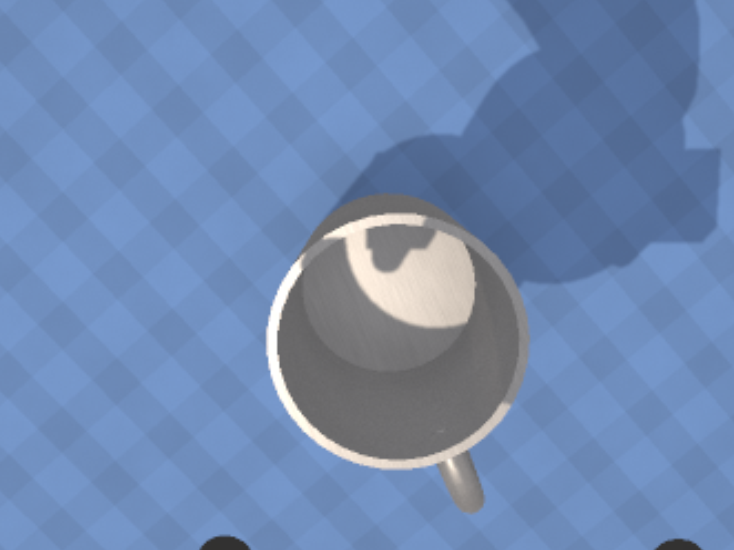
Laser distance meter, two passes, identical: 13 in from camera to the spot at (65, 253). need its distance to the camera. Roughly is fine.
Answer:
The camera is 13 in from the spot at (65, 253).
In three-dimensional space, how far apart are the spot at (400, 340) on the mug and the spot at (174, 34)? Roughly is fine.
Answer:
It comes to 6 in.
